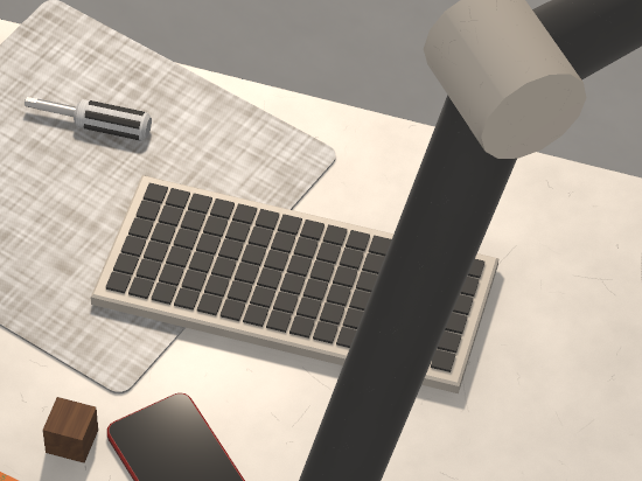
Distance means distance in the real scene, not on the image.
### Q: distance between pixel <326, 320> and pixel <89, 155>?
approx. 0.27 m

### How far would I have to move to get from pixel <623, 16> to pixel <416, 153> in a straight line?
approx. 0.65 m

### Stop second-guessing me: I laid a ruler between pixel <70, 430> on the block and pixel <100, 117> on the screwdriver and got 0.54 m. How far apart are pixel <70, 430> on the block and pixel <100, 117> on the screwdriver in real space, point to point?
0.54 m

